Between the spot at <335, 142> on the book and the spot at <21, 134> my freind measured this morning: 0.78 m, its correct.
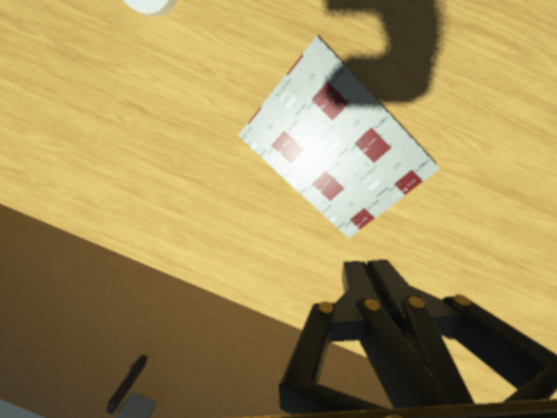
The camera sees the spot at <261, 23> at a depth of 0.448 m.
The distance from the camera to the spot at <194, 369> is 3.037 m.
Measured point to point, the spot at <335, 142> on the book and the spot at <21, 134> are 0.78 m apart.
